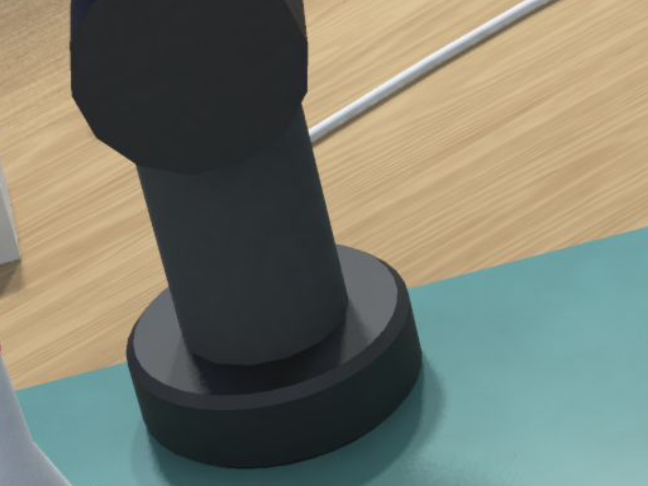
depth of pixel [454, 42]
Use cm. 151.7 centimeters from the camera.
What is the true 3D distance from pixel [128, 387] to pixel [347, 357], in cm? ~11.9 centimeters
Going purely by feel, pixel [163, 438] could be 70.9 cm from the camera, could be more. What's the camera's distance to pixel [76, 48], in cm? The camera is 117.9 centimeters from pixel [76, 48].
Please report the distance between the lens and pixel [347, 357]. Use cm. Estimated at 126 centimeters.
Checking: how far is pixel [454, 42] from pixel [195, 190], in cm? 31.5 centimeters or so.
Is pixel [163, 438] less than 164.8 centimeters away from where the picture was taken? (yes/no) Yes.
